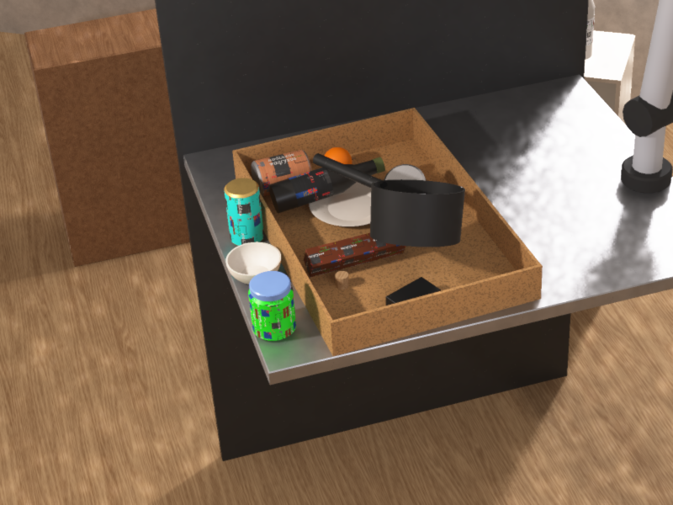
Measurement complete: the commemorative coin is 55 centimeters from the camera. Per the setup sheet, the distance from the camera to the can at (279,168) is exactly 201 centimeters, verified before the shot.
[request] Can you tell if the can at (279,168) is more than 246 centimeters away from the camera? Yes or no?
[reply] No.
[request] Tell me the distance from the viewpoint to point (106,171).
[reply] 292 centimeters.
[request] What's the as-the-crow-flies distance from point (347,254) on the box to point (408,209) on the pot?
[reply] 14 centimeters.
